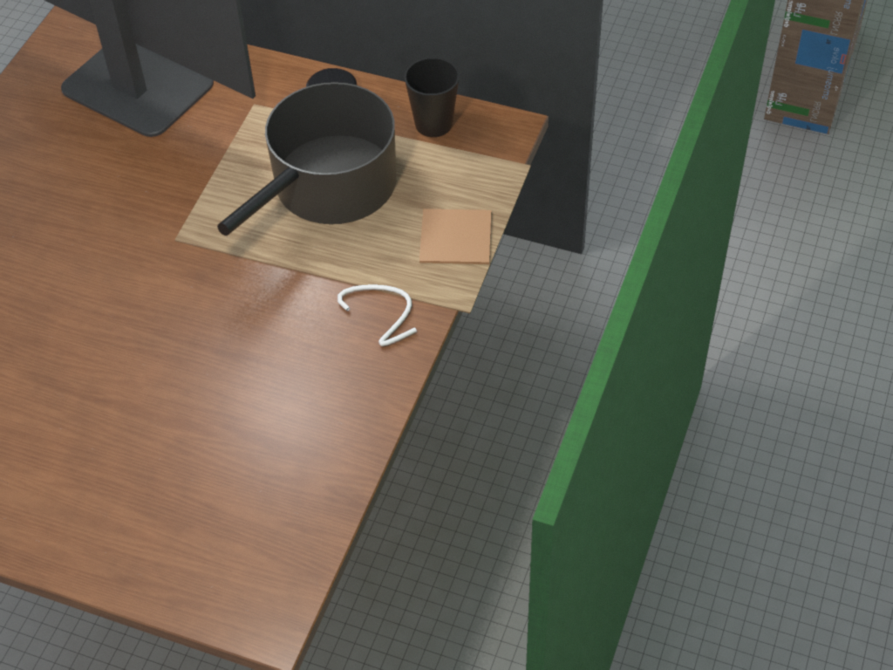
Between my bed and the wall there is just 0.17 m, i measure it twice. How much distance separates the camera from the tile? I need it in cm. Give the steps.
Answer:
Actual size ≈ 10.5 cm
Edge pixels: (422, 235), (490, 237)
Size in pixels = √((490 - 422)² + (237 - 235)²) = 68 px
Focal length ≈ 1500 px
Depth = focal length · actual size / size in pixels = 1500 · 10.5 / 68 = 231.6 cm
